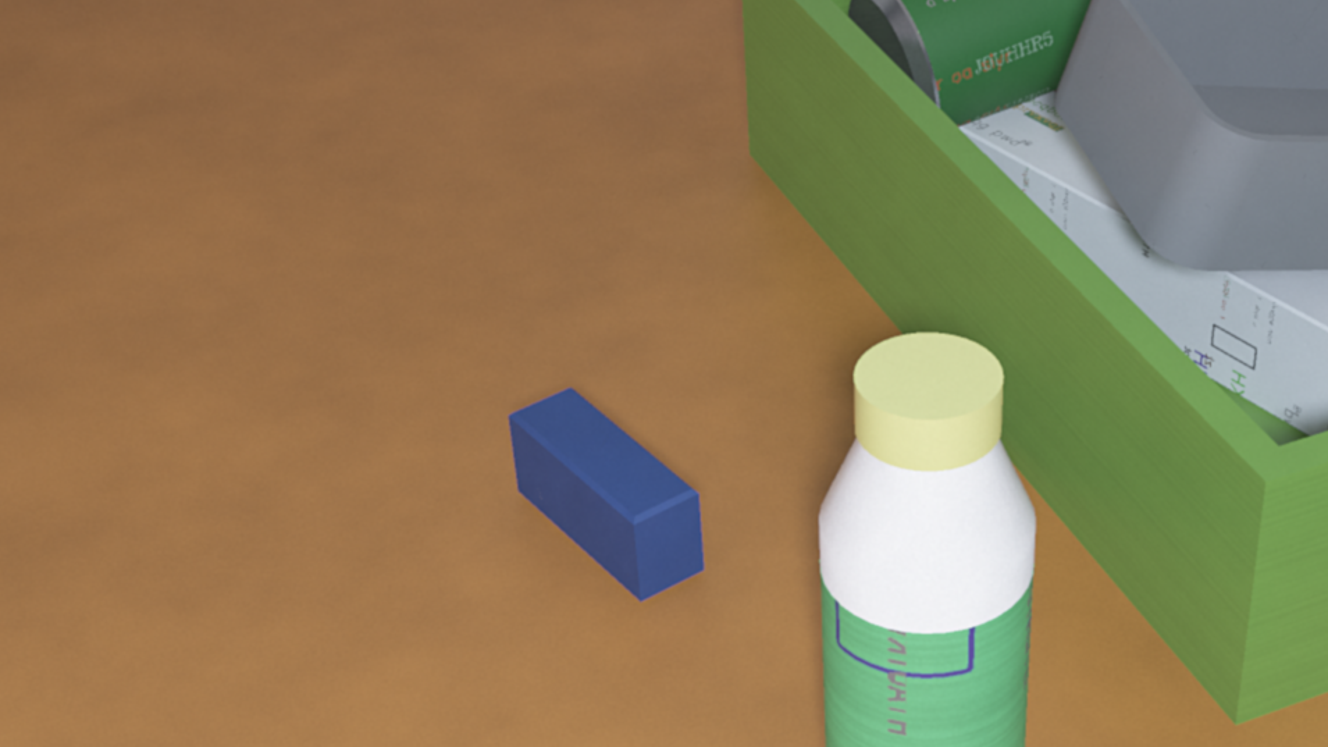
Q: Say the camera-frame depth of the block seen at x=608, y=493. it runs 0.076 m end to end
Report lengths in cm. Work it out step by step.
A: Actual span = 7.6 cm, as given
Opposite edges: (518, 411), (697, 572)
Span in the image = sqrt((697 - 518)^2 + (572 - 411)^2) = 241 px
Focal length ≈ 2350 px
Depth = focal length * actual span / span in the image = 2350 * 7.6 / 241 = 74.1 cm
